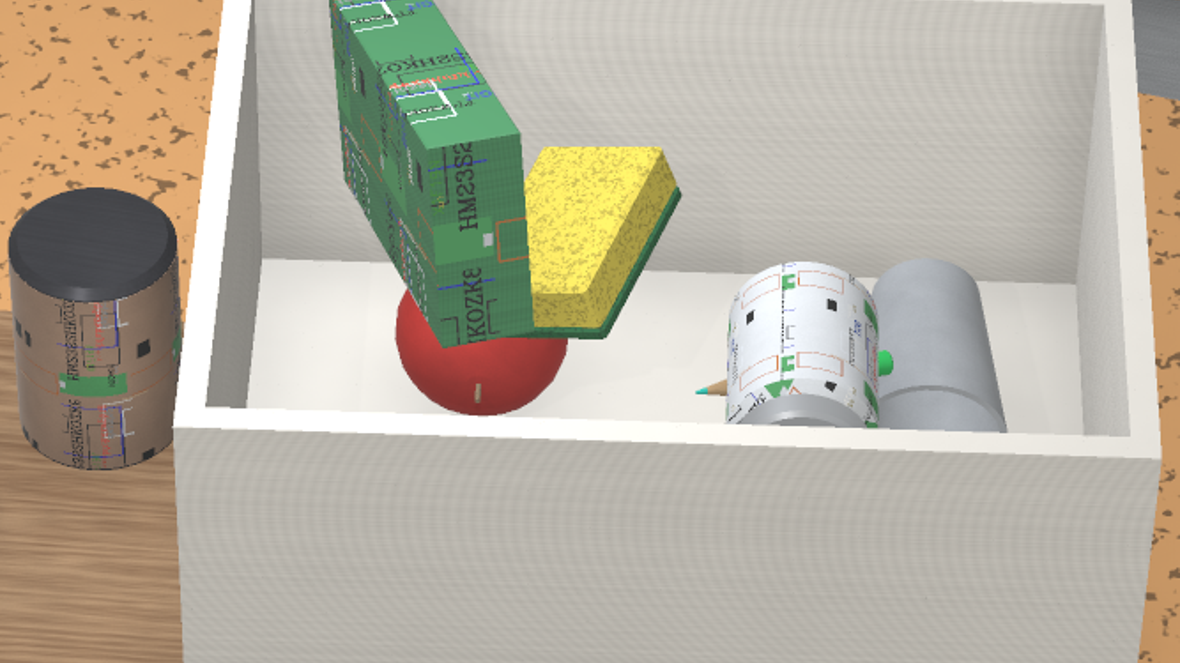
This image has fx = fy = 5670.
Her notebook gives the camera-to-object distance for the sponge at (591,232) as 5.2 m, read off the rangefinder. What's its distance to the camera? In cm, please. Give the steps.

Depth = 520.0 cm (from the question)
No estimate is needed, so the answer is 520.0 cm.
